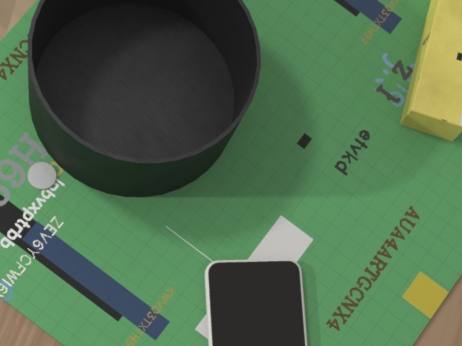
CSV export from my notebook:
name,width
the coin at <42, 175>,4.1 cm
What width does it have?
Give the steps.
Physical span = 4.1 cm (your figure)
There's nothing to calculate: the width is 4.1 cm.
